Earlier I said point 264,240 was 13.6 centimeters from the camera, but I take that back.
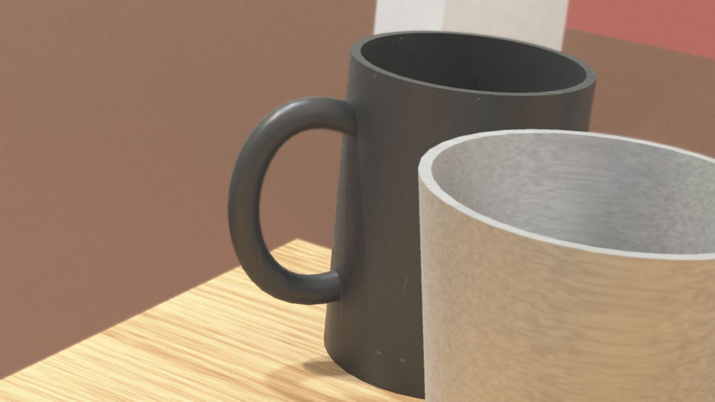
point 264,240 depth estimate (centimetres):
294.8
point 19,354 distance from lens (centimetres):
237.7
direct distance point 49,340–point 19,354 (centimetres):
7.1
